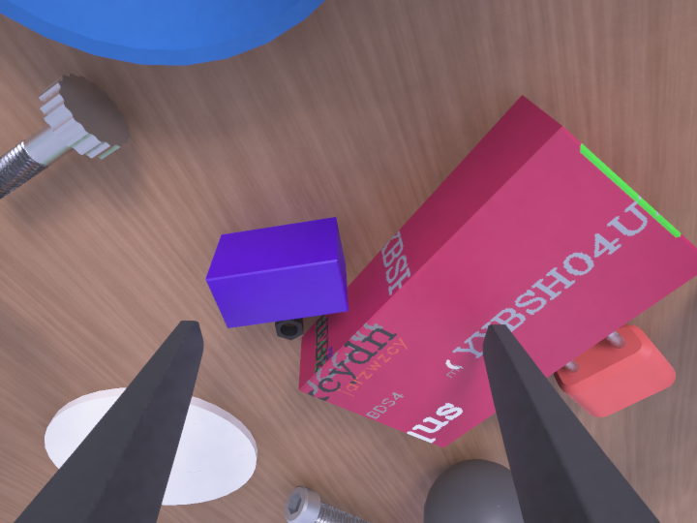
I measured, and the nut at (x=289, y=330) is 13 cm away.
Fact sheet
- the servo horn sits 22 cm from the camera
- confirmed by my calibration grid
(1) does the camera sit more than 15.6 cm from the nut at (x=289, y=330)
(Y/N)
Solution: N
